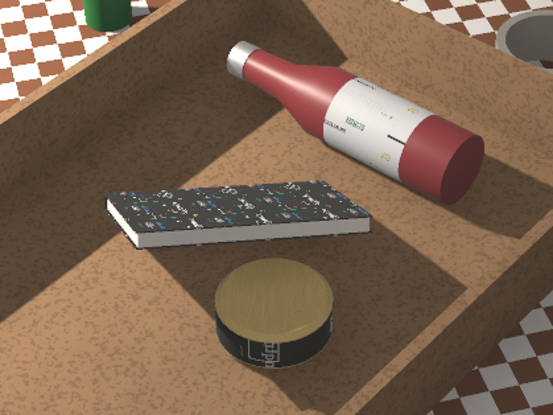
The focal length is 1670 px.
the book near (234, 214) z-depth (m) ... 1.215
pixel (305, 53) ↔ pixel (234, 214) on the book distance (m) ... 0.295
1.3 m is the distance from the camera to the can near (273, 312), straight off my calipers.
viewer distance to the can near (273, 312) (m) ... 1.3
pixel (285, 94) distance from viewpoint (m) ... 1.5
